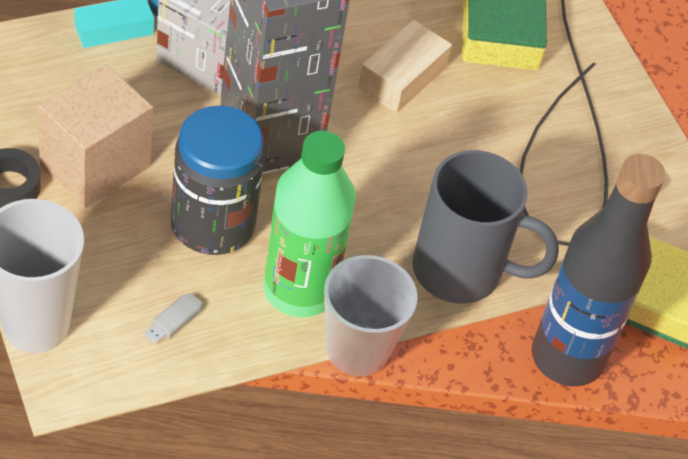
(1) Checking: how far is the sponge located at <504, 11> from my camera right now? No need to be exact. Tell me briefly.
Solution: About 5 ft from the camera.
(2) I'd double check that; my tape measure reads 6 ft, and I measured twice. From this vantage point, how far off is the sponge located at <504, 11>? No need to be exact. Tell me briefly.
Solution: It's 6 ft.
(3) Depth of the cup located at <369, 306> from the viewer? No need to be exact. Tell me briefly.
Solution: 5 ft from the camera.
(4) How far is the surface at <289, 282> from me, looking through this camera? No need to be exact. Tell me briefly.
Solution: The depth is 5 ft.
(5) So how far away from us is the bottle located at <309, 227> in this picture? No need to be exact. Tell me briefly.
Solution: 5 ft.
